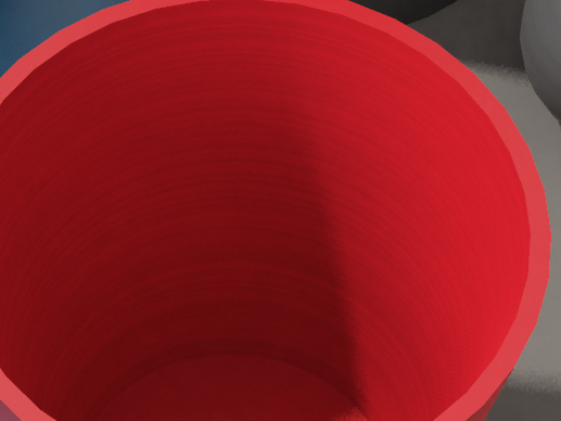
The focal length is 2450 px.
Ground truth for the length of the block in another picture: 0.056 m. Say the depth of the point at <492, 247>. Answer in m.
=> 0.37
